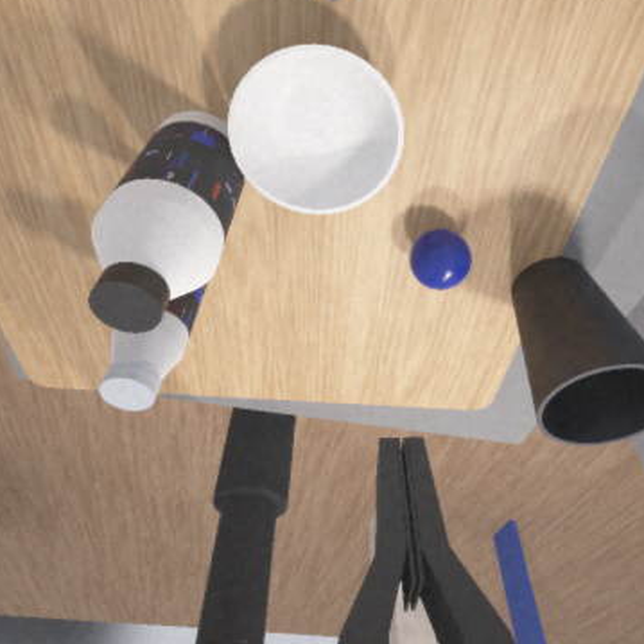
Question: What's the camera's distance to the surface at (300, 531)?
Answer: It's about 277 cm away.

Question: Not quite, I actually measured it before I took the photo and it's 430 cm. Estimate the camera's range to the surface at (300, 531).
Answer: It's 430 cm away.

